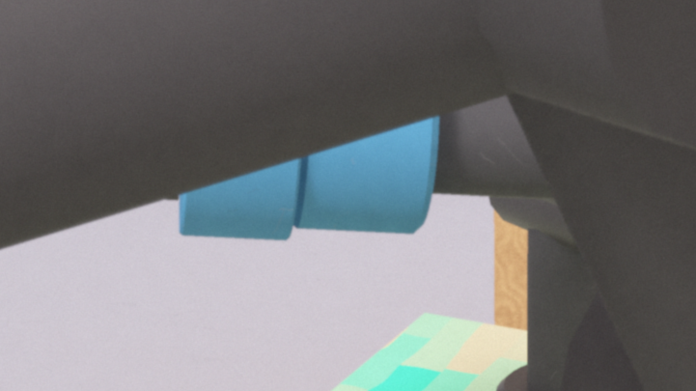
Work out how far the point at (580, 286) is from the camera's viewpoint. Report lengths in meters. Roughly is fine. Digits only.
0.87
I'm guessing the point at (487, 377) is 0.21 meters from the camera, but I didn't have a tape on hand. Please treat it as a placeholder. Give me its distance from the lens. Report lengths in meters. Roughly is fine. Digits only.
1
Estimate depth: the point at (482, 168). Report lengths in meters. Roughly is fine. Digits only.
0.7
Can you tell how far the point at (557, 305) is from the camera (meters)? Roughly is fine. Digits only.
0.88
